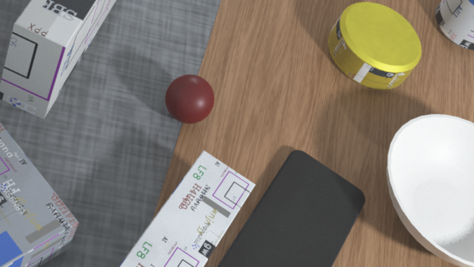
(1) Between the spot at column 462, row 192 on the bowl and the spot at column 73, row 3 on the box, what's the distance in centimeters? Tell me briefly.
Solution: Approximately 37.8 centimetres.
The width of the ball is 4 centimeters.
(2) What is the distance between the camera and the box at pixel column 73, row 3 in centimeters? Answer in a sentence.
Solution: That's 65.4 centimetres.
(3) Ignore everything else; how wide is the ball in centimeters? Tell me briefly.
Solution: 4 centimetres
